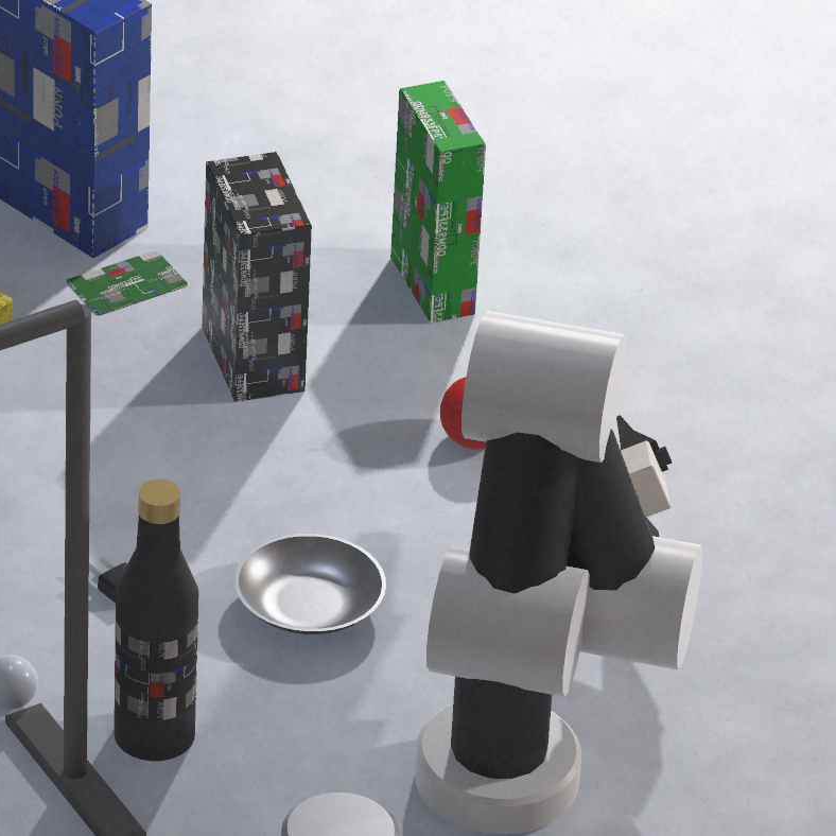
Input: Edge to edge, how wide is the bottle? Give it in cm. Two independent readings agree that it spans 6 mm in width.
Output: About 6 cm, going by the photo. Is 6 mm a typo?
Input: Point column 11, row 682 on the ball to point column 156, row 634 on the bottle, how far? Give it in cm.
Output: about 15 cm
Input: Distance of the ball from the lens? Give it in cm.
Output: about 415 cm
